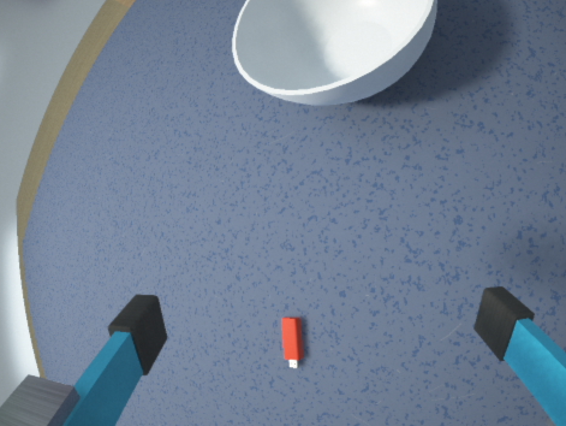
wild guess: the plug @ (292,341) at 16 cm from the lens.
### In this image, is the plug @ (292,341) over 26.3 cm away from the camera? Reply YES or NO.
NO.

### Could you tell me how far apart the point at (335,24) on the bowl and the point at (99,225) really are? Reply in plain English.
Estimated: 42.3 cm.

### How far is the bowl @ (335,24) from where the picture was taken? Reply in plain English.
It's about 23.9 cm away.

